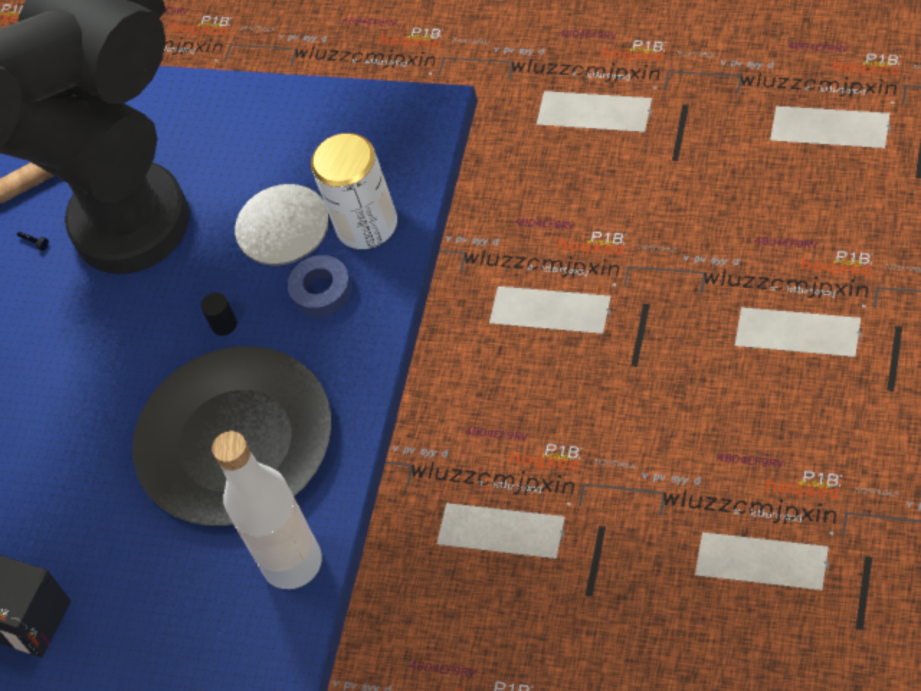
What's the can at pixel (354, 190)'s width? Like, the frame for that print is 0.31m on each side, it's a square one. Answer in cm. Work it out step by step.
Distance ≈ 222.9 cm
Opposite edges: (324, 201), (385, 180)
Size in the image = √((385 − 324)² + (201 − 180)²) = 65 px
Focal length ≈ 2200 px
Physical size = distance × size in the image ÷ focal length = 222.9 × 65 ÷ 2200 = 6.6 cm
